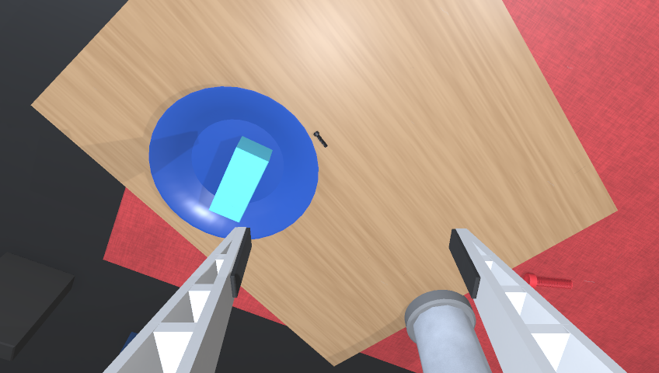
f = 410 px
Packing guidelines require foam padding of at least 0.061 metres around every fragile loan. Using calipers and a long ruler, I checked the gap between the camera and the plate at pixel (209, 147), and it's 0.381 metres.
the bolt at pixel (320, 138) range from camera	0.377 metres.
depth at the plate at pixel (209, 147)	0.381 metres.
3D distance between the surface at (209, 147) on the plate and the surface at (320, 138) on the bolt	0.104 metres.
